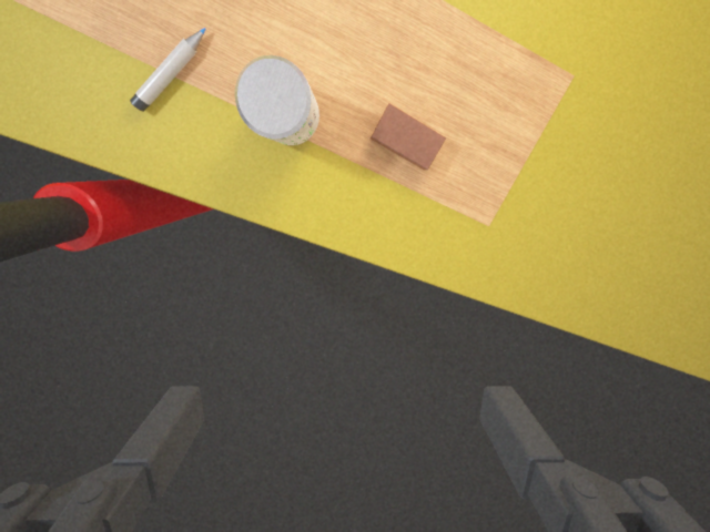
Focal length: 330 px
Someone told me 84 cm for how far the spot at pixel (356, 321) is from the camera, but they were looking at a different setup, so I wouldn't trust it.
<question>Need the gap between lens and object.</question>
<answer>130 cm</answer>
